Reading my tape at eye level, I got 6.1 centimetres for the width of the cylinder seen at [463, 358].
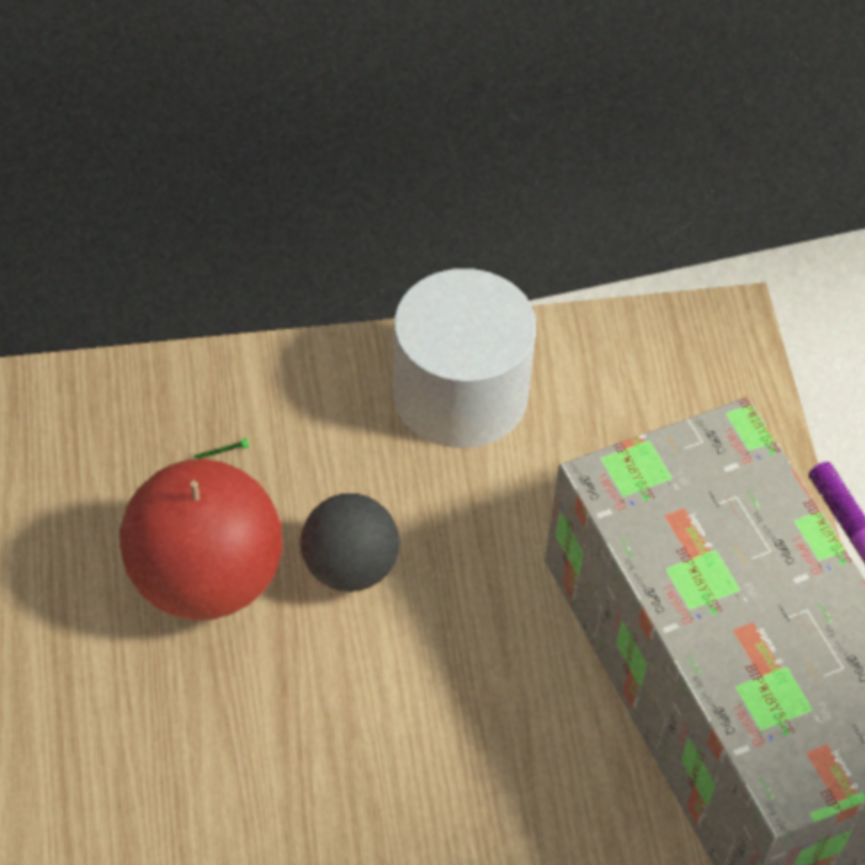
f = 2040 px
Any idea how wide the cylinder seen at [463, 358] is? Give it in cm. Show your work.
Actual span: about 6.1 cm (from the question)
Answer: 6.1 cm
